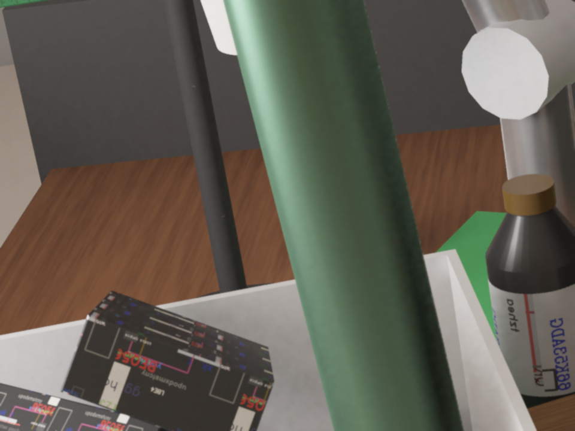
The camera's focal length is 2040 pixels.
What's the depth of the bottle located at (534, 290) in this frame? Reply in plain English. The depth of the bottle located at (534, 290) is 45.9 inches.
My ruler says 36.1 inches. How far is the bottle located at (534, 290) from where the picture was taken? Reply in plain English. The depth of the bottle located at (534, 290) is 36.1 inches.
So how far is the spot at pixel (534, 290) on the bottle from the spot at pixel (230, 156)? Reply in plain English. The spot at pixel (534, 290) on the bottle and the spot at pixel (230, 156) are 17.4 inches apart.
